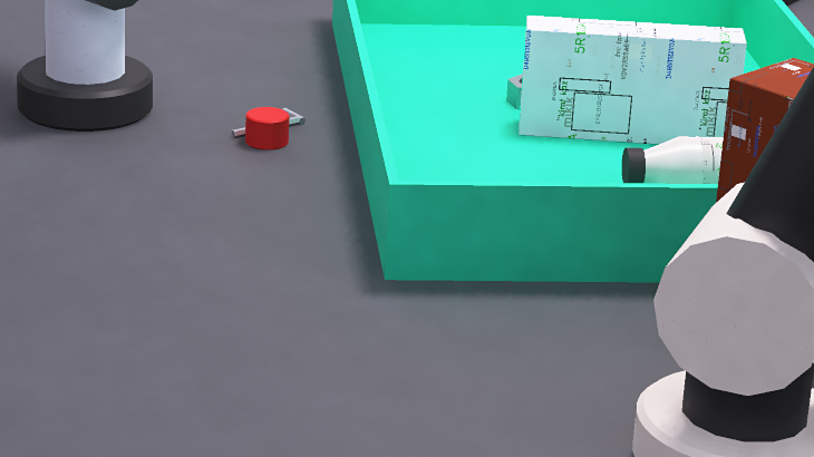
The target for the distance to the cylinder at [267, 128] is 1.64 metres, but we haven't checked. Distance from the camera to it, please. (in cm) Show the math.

Actual size ~ 3.5 cm
Edges: (245, 128), (288, 128)
Size in pixels = 288 - 245 = 43 px
Focal length ~ 2190 px
Distance = focal length * actual size / size in pixels = 2190 * 3.5 / 43 = 178.3 cm
